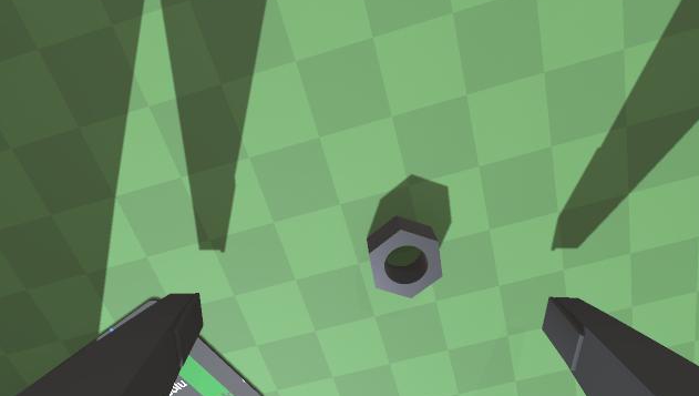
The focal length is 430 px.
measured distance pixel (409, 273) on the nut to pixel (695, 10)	97 millimetres
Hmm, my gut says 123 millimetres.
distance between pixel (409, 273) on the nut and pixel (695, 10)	97 millimetres
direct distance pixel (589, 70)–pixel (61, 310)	168 millimetres
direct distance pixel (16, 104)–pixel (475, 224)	129 millimetres
